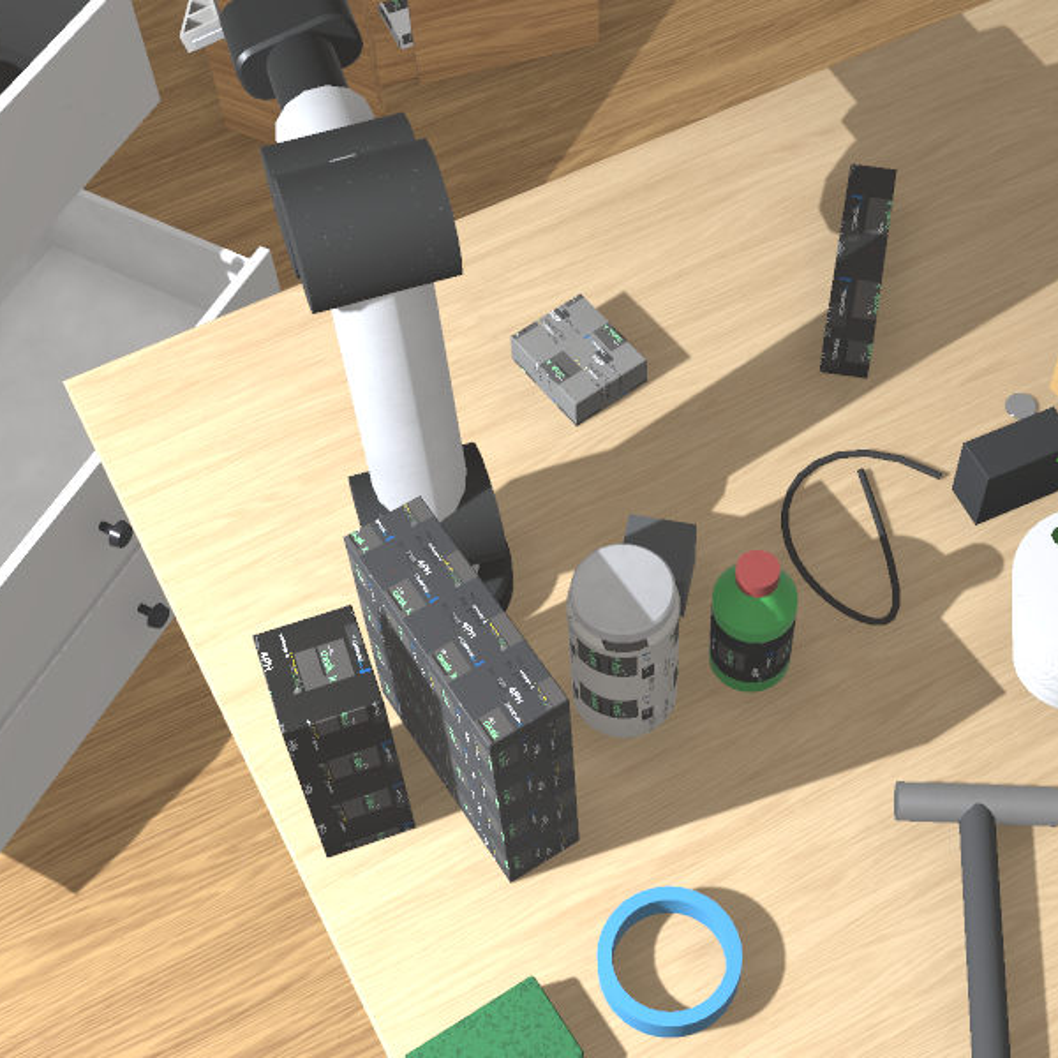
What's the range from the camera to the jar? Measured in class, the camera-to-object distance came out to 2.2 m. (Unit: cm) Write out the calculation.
Distance from the camera = 220.0 cm (your figure)
So the depth is 220.0 cm.
